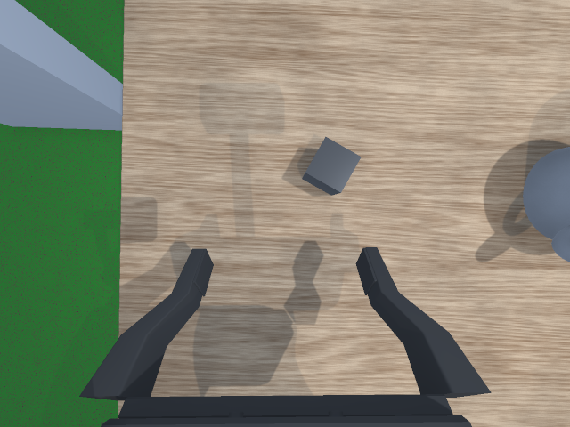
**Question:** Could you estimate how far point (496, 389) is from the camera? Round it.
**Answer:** About 0.19 meters.

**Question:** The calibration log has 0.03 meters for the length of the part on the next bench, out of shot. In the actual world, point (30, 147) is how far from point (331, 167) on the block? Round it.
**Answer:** About 1.6 meters.

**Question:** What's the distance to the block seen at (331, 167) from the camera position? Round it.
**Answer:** About 0.15 meters.

